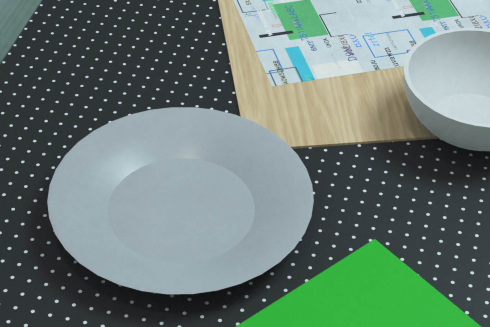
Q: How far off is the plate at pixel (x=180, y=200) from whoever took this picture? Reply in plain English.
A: Measured from the camera, the plate at pixel (x=180, y=200) is 0.691 m away.
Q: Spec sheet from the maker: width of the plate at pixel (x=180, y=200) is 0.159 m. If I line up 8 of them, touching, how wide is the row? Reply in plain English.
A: Going by the figure you gave, it's 1.272 m.
